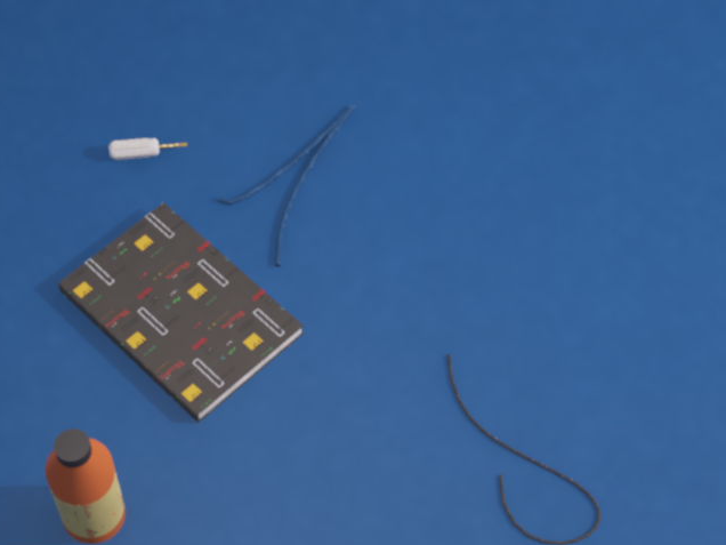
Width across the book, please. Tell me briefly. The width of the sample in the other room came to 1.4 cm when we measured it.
Edge to edge, the book spans 14.4 cm.

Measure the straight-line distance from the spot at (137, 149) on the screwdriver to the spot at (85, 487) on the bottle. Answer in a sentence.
The distance from the spot at (137, 149) on the screwdriver to the spot at (85, 487) on the bottle is 44.1 cm.

